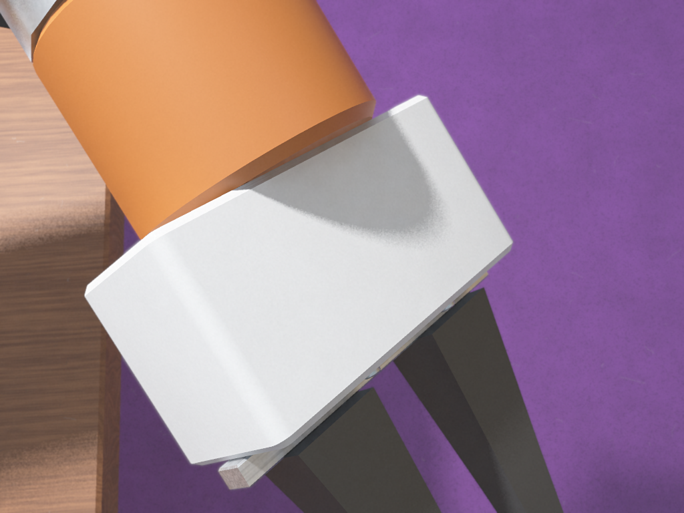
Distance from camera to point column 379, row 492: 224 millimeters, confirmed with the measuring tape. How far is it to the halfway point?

112 millimeters

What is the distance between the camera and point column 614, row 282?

1253 millimeters

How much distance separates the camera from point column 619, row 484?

1148 millimeters

